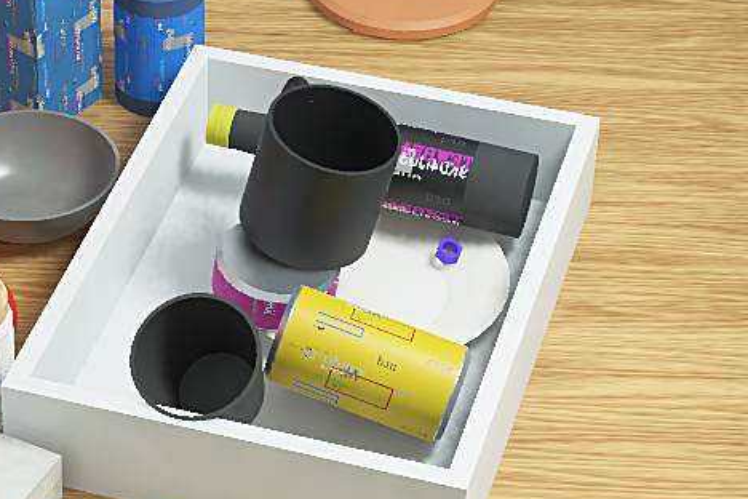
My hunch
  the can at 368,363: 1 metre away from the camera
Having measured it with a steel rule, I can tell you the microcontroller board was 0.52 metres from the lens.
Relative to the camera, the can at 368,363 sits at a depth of 1.79 metres.
